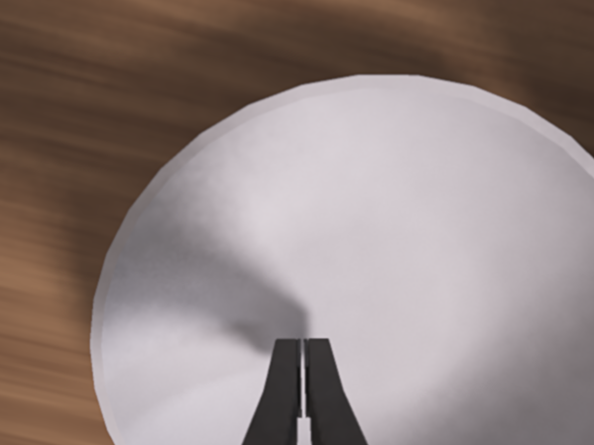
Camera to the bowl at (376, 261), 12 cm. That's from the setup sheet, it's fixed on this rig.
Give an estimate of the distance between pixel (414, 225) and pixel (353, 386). 5.2 cm
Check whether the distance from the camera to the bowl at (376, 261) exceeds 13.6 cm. No
